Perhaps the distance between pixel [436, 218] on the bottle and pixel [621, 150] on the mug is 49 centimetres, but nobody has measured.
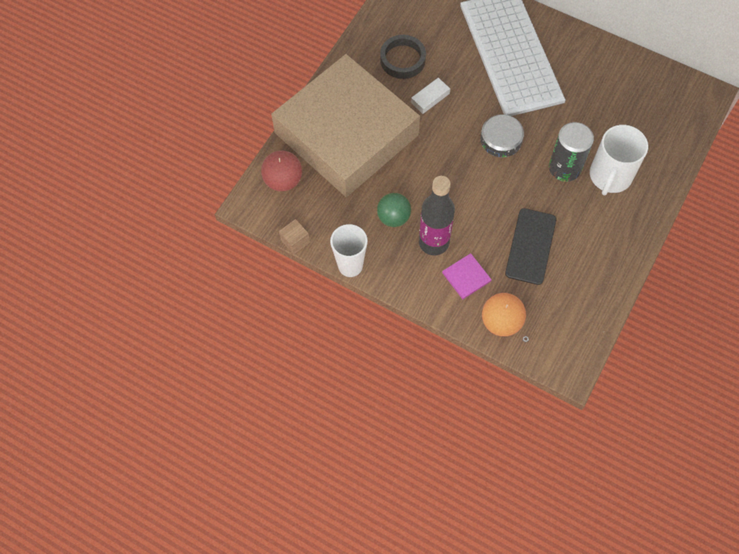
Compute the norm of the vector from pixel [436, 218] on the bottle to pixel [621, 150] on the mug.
Around 45 centimetres.
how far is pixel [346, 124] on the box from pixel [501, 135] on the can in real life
Around 31 centimetres.
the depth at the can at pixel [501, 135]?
Around 186 centimetres.
